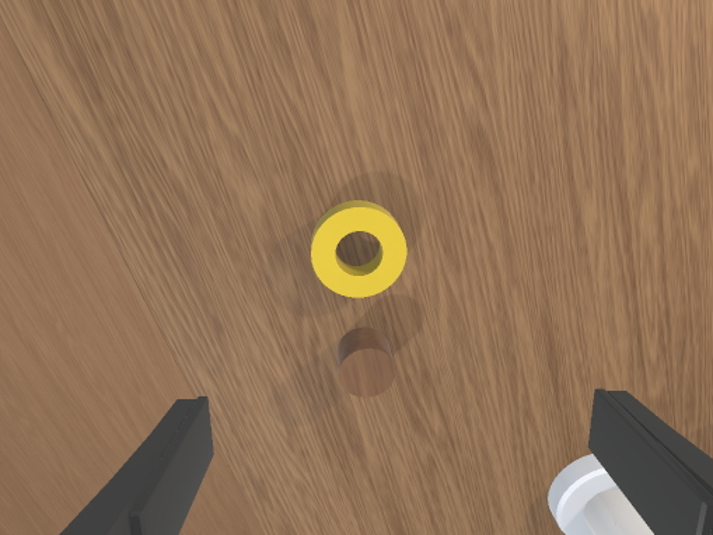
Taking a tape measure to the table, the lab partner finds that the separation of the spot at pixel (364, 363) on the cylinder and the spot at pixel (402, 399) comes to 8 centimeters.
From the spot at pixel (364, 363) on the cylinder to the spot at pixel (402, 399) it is 8 centimeters.
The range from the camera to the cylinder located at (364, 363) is 38 centimeters.
